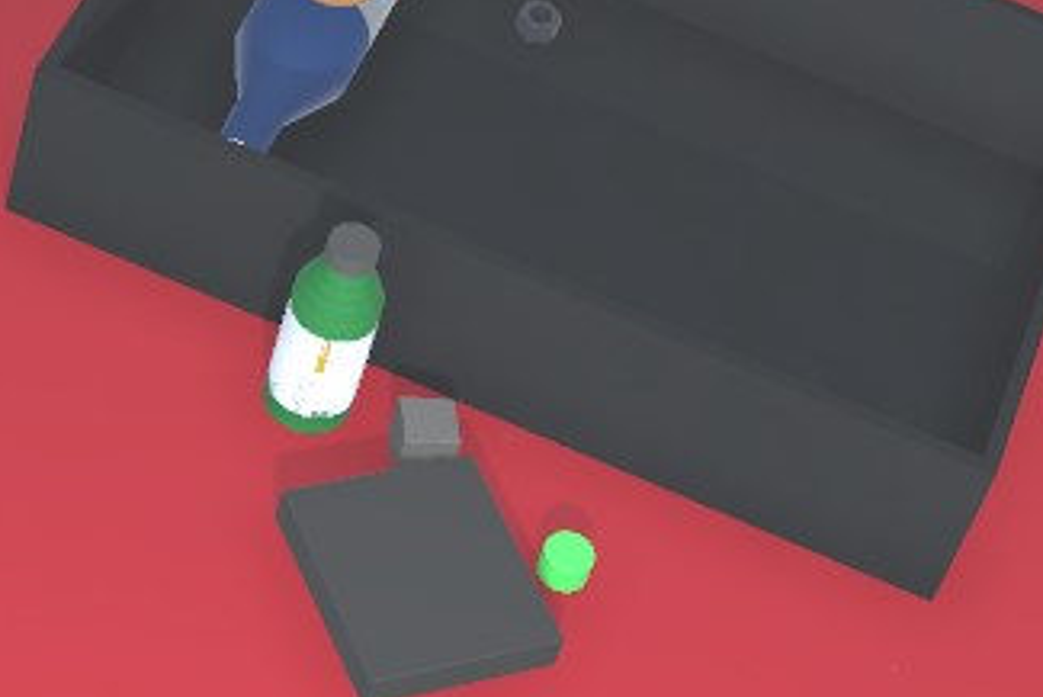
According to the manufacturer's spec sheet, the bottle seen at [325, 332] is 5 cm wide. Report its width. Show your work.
Physical span = 5.0 cm (your figure)
Answer: 5.0 cm
